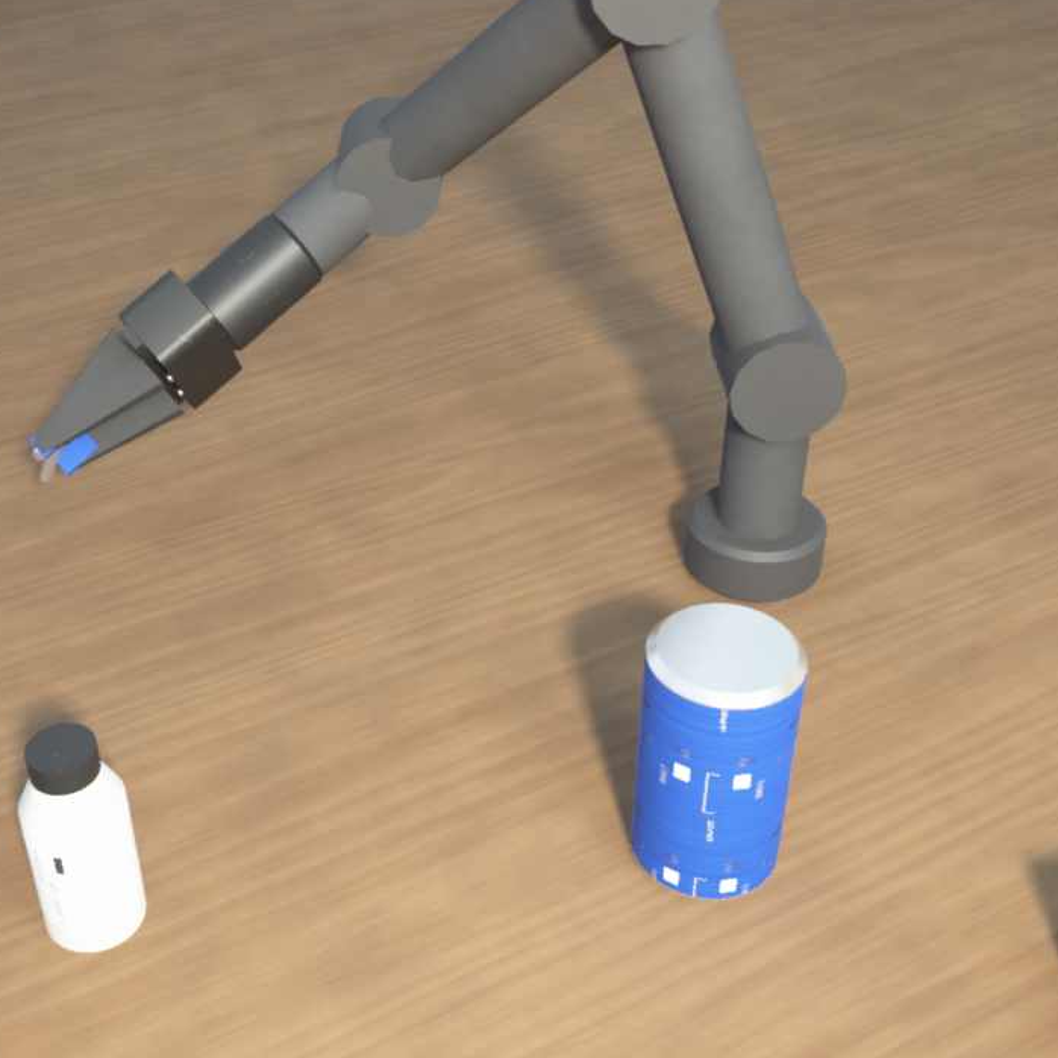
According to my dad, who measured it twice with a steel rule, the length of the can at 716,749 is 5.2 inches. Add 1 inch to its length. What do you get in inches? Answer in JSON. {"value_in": 6.2}
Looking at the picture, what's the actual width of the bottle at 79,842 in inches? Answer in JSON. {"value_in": 1.7}
